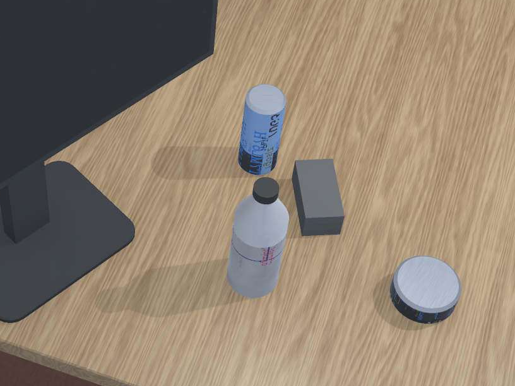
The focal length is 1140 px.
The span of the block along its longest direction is 0.1 metres.
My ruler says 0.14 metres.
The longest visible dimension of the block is 0.14 metres.
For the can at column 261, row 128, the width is 0.07 metres.
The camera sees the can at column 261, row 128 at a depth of 1.98 metres.
